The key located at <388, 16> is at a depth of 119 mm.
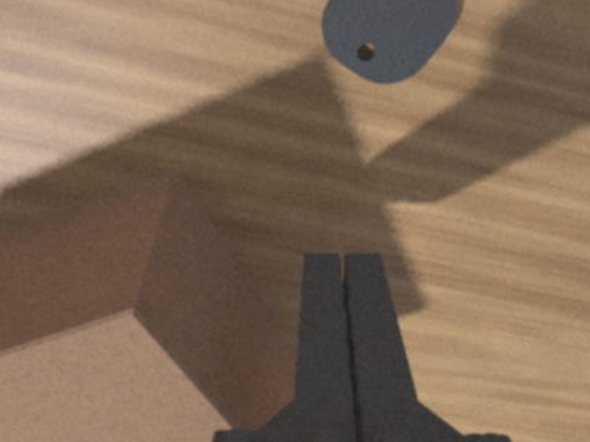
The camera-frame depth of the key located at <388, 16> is 119 mm.
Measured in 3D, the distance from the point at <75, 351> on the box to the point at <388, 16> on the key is 94 mm.
